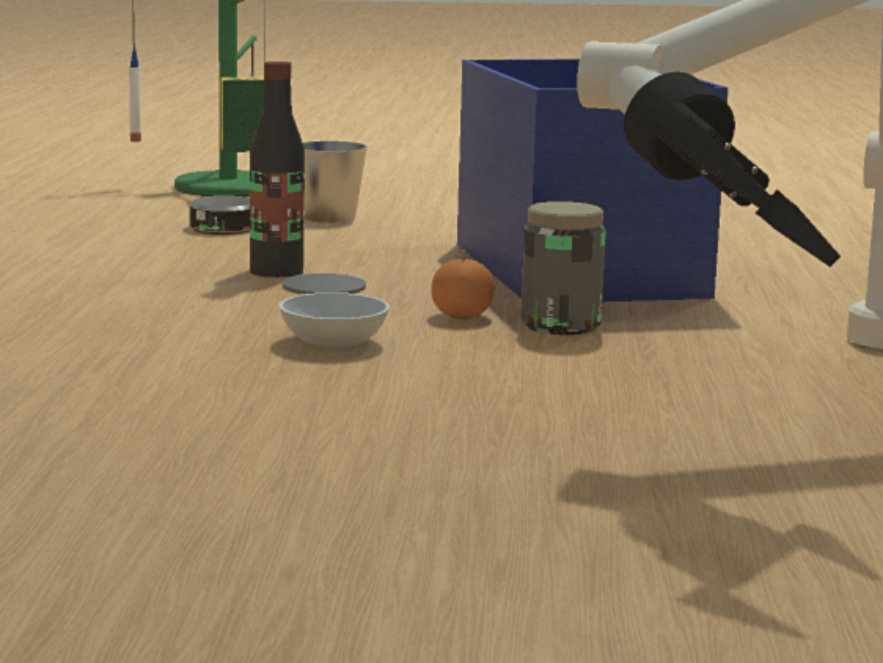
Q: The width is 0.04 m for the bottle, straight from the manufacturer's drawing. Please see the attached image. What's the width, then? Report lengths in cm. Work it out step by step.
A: True size ~ 4.0 cm (as stated)
There's nothing to calculate: the width is 4.0 cm.
